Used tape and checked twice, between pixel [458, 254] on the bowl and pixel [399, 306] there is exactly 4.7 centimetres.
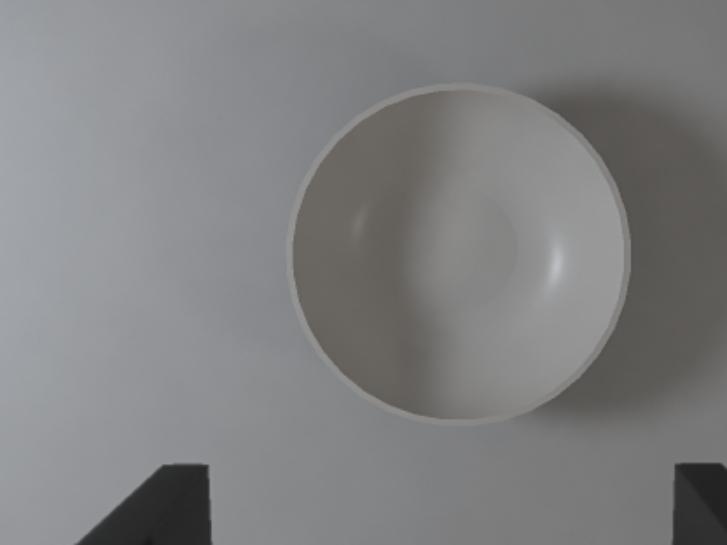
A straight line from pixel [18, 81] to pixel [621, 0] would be 35.7 centimetres long.
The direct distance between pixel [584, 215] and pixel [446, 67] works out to 11.8 centimetres.
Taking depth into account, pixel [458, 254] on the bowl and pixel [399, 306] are 4.7 centimetres apart.
